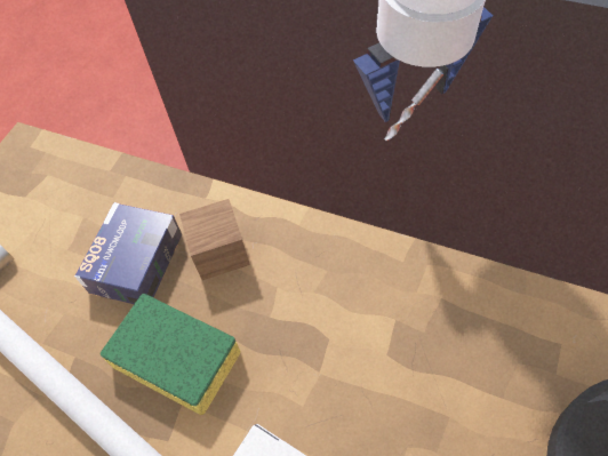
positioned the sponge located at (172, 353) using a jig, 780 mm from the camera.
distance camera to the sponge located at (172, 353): 780 mm.
